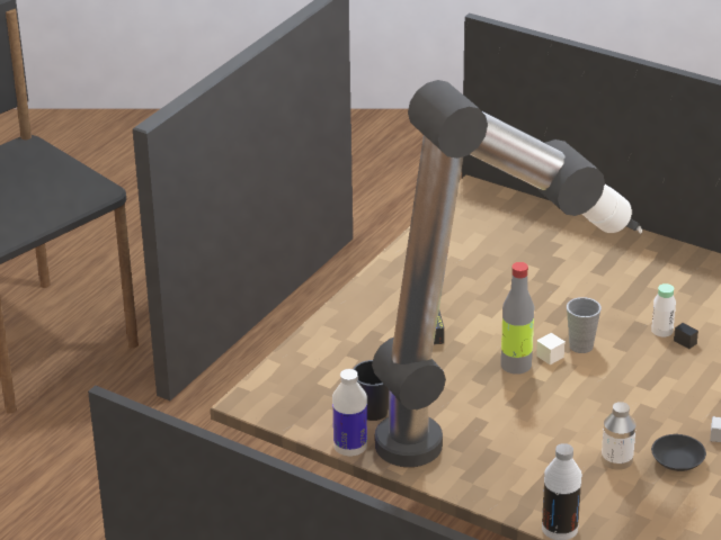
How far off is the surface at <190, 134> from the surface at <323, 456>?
4 ft

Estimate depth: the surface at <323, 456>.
12 ft

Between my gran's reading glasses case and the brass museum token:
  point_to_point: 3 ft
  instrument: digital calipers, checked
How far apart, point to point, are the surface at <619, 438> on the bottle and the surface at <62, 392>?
6 ft

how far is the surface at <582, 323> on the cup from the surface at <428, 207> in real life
2 ft

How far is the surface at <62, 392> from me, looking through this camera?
16 ft

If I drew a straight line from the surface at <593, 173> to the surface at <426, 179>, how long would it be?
1 ft

